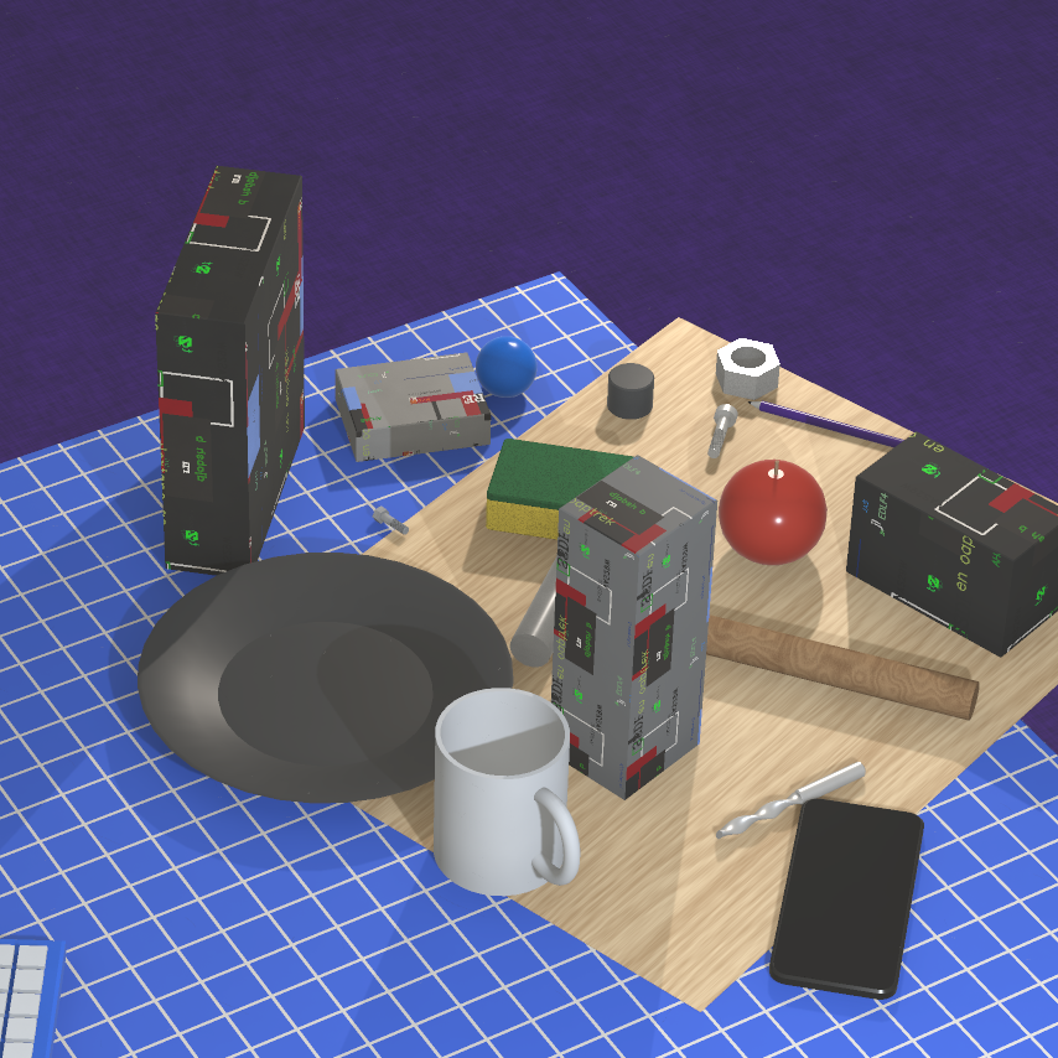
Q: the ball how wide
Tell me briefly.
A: The ball has a width of 4 centimeters.
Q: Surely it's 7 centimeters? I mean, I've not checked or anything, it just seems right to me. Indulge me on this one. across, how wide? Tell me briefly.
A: Measured across, the ball comes to 4 centimeters.
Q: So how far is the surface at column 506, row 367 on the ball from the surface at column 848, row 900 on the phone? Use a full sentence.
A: From the surface at column 506, row 367 on the ball to the surface at column 848, row 900 on the phone it is 52 centimeters.
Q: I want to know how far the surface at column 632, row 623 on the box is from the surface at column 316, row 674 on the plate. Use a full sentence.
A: The straight-line distance between the surface at column 632, row 623 on the box and the surface at column 316, row 674 on the plate is 26 centimeters.
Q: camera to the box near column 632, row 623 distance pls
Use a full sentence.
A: In camera coordinates, the box near column 632, row 623 has a depth of 235 centimeters.
